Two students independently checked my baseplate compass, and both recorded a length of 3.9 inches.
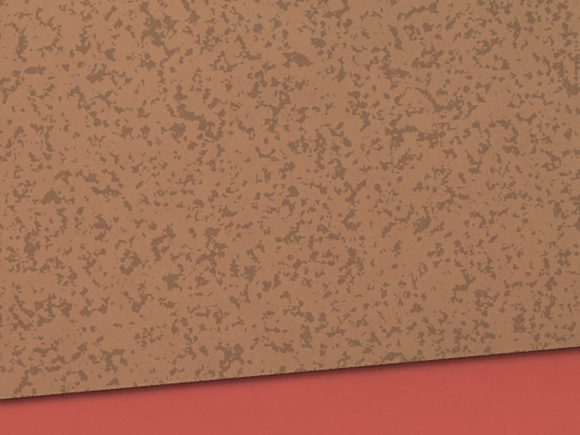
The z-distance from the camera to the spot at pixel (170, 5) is 8.7 inches.
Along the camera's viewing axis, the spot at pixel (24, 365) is 8.9 inches out.
